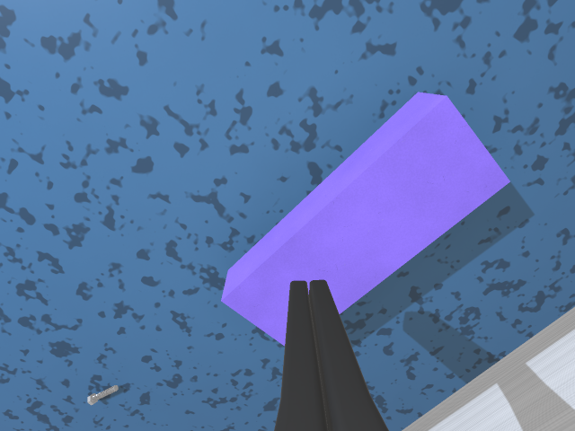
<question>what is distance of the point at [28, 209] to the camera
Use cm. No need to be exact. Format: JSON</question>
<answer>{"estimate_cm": 17}</answer>
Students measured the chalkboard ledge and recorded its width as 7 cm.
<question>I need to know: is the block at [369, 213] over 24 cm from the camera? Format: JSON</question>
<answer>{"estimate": false}</answer>
